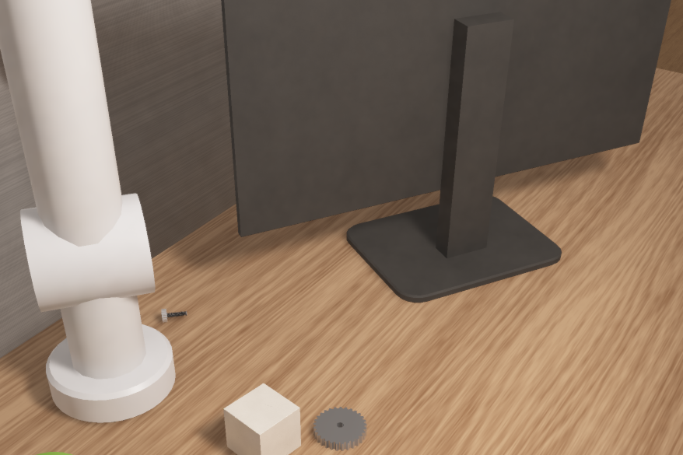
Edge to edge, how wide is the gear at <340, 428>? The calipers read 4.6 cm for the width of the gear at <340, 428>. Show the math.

Physical size ≈ 4.6 cm (given)
No estimate is needed, so the answer is 4.6 cm.
